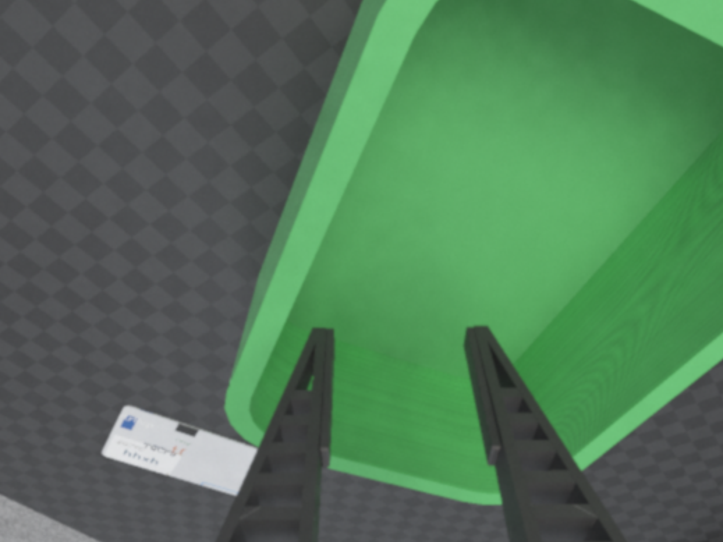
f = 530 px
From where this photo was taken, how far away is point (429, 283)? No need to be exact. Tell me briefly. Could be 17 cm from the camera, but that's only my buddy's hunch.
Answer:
Maybe 22 cm.
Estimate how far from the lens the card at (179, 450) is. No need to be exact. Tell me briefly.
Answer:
About 30 cm.
